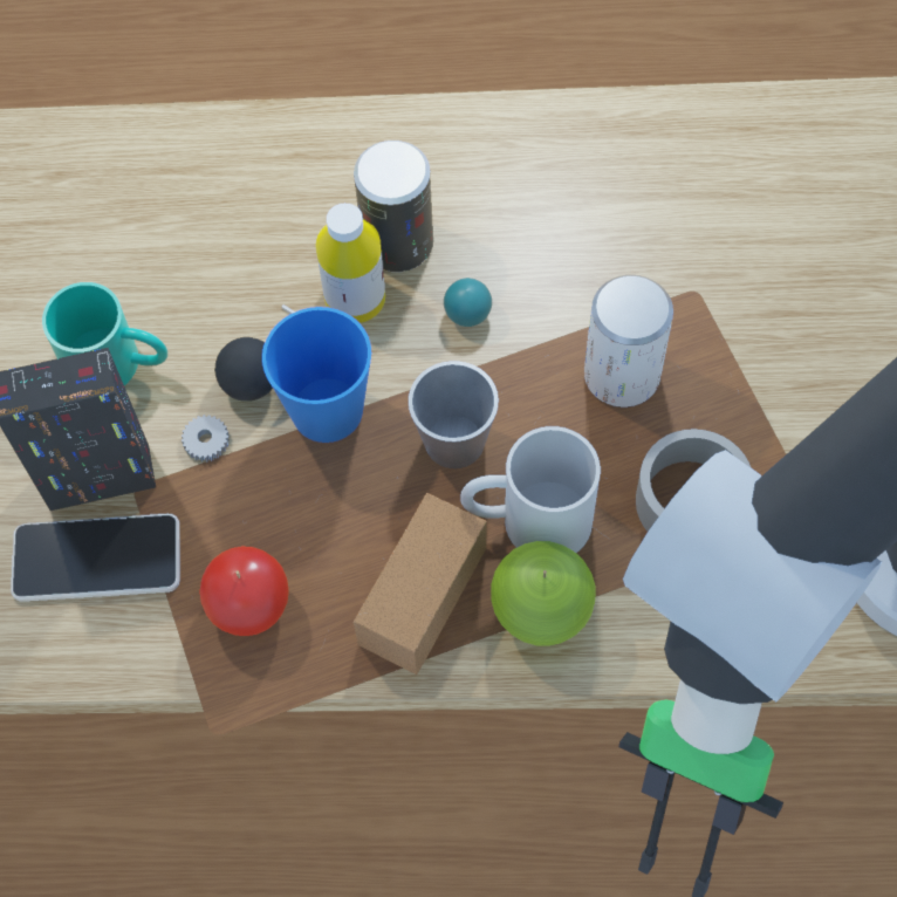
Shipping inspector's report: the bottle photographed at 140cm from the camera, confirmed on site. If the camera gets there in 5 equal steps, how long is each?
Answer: Going by the figure you gave, it's 28cm.
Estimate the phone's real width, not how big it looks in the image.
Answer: 7cm wide.
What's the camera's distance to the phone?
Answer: The camera is 139cm from the phone.
